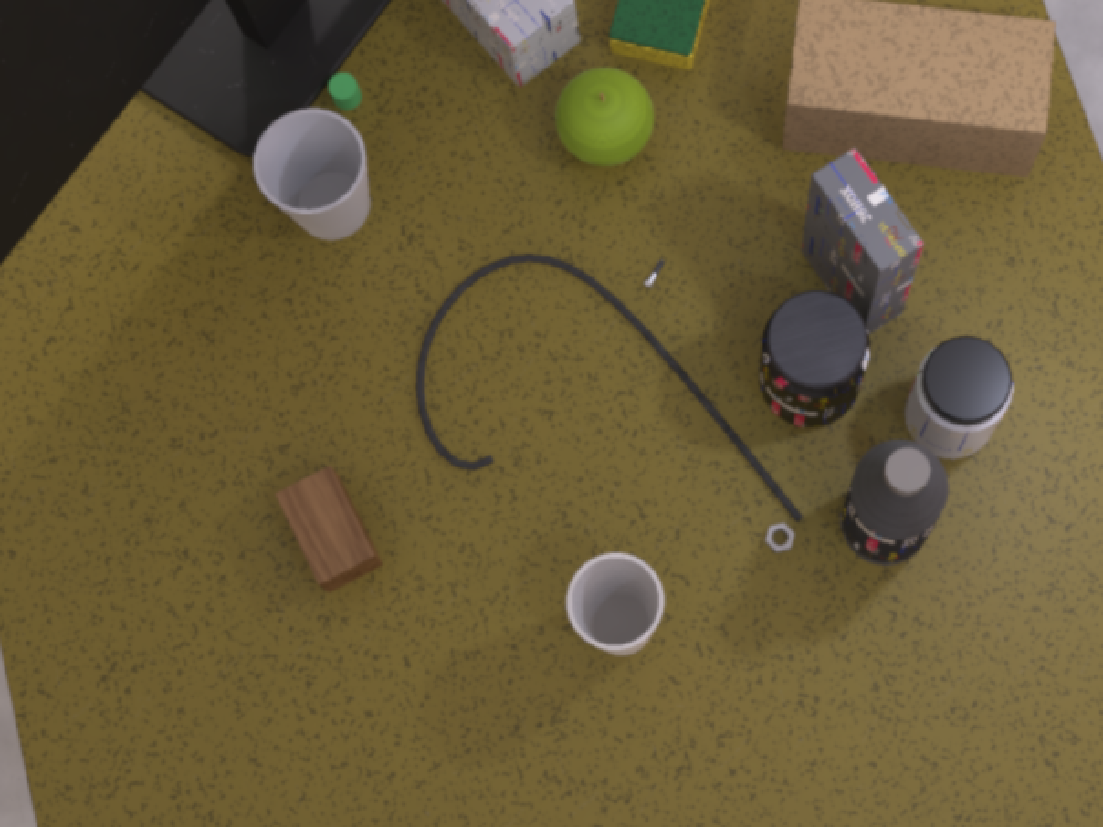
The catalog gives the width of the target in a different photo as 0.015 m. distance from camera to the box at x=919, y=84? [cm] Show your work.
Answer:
Actual size ≈ 12.4 cm
Edge pixels: (911, 164), (929, 8)
Size in pixels = √((929 − 911)² + (164 − 8)²) = 157 px
Focal length ≈ 2080 px
Depth = focal length × actual size / size in pixels = 2080 × 12.4 / 157 = 164.3 cm
